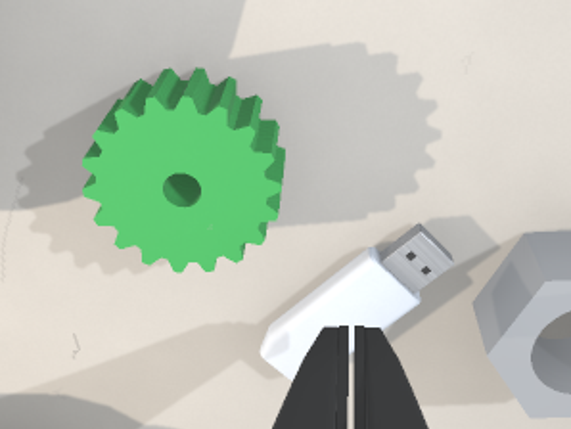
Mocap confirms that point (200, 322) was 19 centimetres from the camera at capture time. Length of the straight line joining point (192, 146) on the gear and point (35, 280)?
I get 6.3 centimetres.
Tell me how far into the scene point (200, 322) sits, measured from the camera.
19 centimetres.
